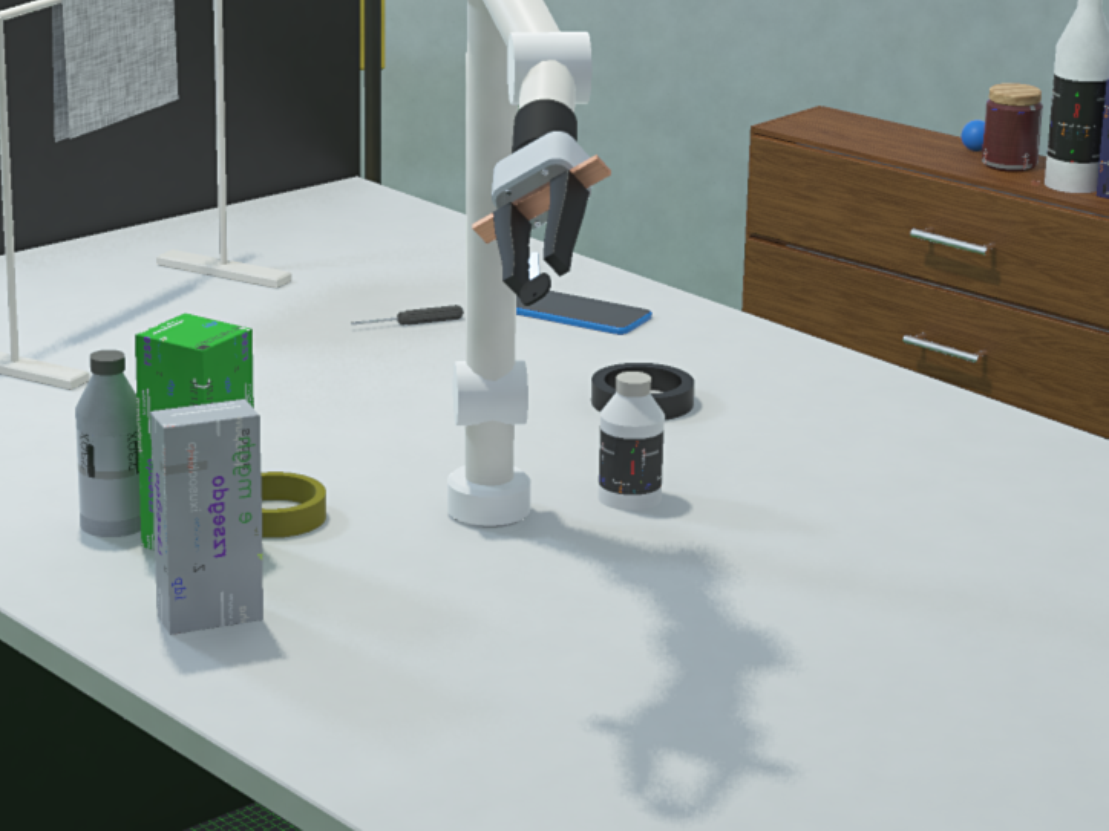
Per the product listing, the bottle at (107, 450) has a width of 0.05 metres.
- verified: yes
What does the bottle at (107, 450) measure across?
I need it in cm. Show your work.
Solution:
True size = 5.0 cm (as stated)
So the width is 5.0 cm.
